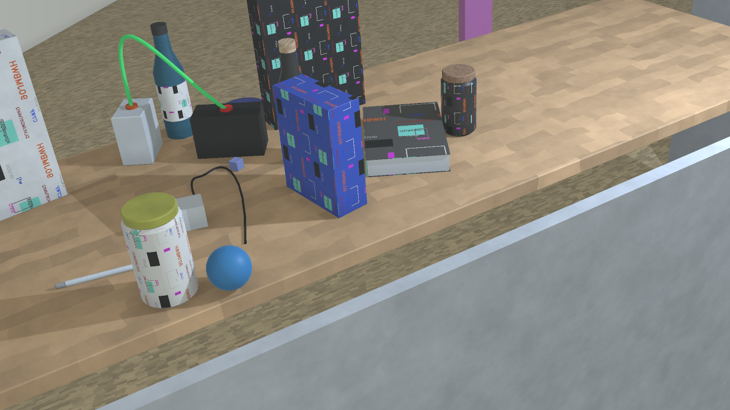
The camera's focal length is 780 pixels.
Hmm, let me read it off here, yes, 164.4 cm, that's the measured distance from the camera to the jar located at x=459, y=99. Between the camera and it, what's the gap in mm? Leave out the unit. 1644
